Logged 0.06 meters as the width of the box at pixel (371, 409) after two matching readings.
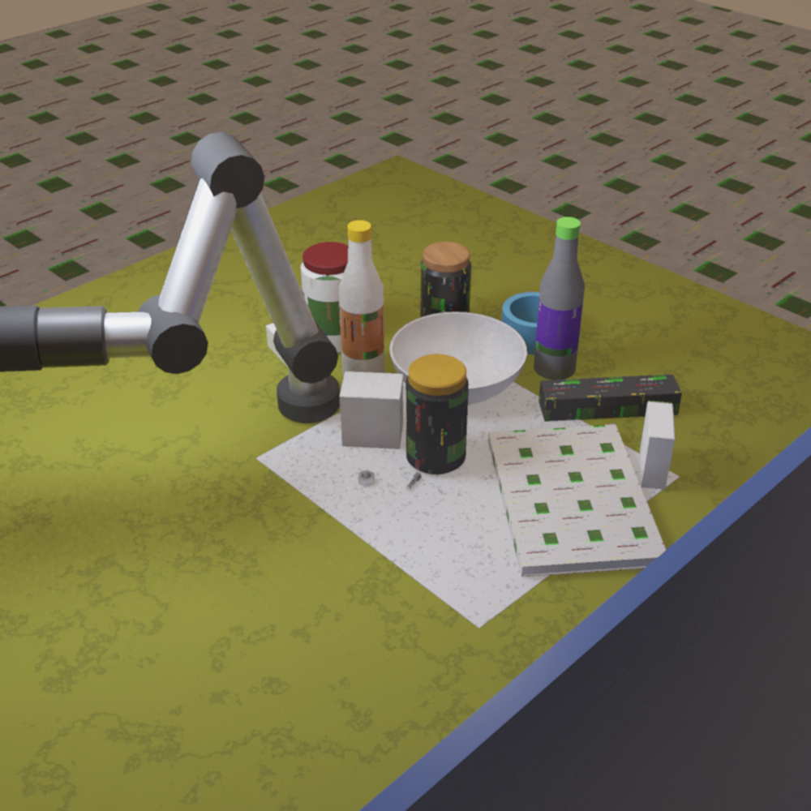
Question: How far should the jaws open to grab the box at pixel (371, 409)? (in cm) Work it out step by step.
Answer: Physical size = 6.0 cm, as given
There's nothing to calculate: the width is 6.0 cm.
